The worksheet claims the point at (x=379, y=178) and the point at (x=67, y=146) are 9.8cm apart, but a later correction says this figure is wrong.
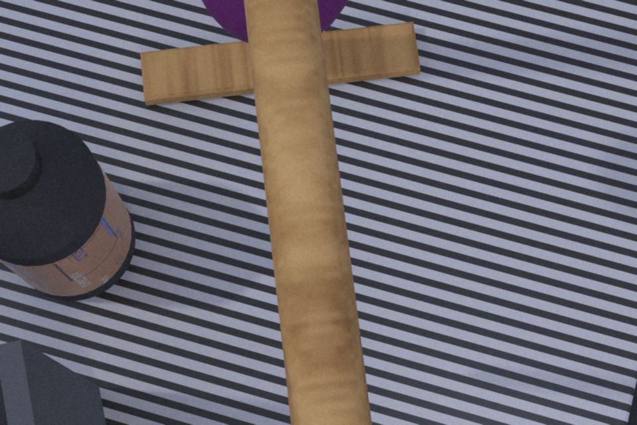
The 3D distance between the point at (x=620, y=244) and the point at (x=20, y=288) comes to 33.8cm.
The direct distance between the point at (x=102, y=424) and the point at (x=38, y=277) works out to 9cm.
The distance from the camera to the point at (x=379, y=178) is 66.7cm.
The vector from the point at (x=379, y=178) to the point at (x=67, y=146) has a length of 19.4cm.
